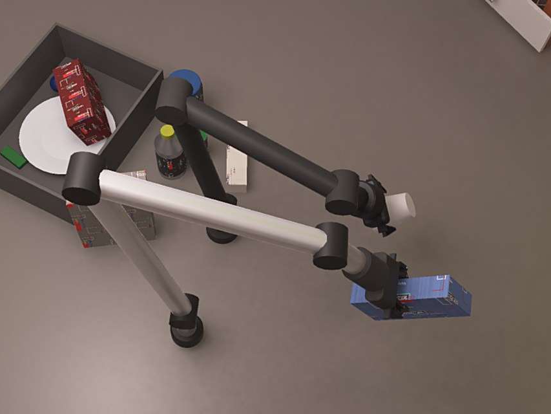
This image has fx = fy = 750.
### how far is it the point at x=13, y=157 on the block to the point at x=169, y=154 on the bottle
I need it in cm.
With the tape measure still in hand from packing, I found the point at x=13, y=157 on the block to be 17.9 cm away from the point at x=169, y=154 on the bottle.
No need to estimate: it's 17.9 centimetres.

